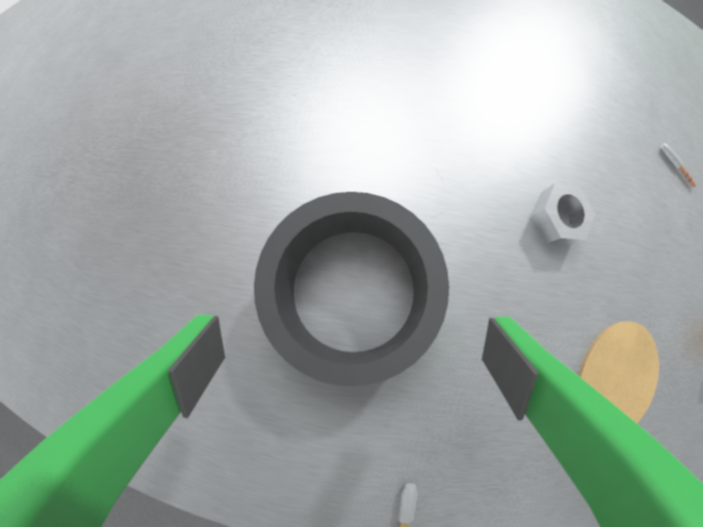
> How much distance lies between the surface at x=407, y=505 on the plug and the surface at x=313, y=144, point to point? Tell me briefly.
About 25.5 cm apart.
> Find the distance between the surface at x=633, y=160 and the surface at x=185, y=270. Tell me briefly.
Straight line: 38.1 cm.
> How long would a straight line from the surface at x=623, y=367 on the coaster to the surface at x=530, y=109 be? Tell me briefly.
I get 21.6 cm.
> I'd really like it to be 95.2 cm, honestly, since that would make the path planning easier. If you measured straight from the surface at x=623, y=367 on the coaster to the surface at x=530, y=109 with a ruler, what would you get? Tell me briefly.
Roughly 21.6 cm in a straight line.
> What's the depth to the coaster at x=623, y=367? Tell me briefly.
The coaster at x=623, y=367 sits about 19.1 cm away.
